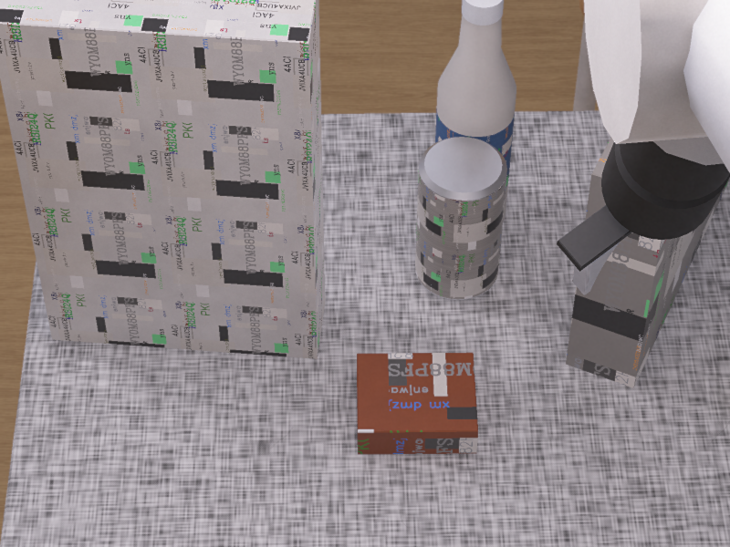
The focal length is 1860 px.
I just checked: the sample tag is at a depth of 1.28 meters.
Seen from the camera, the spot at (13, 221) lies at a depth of 2.67 meters.
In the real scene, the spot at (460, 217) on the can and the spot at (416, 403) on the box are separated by 0.14 meters, point to point.
